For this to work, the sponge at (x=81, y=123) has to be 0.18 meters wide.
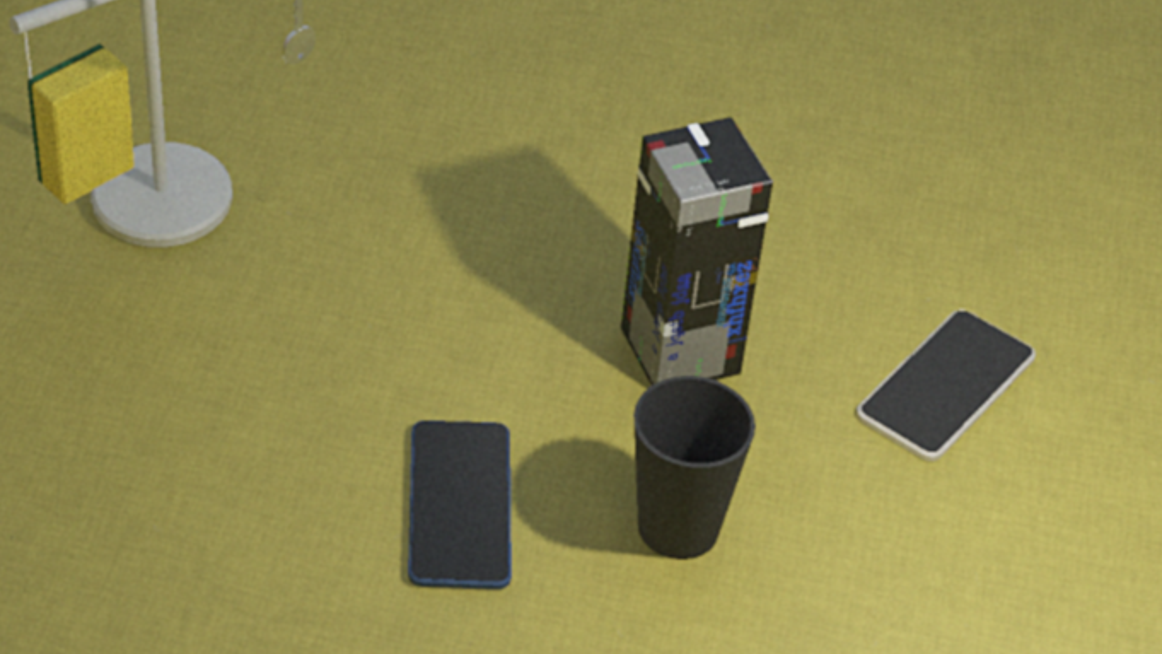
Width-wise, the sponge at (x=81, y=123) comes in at 0.07 meters.
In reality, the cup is 0.07 meters wide.
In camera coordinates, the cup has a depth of 1.67 meters.
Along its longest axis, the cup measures 0.12 meters.
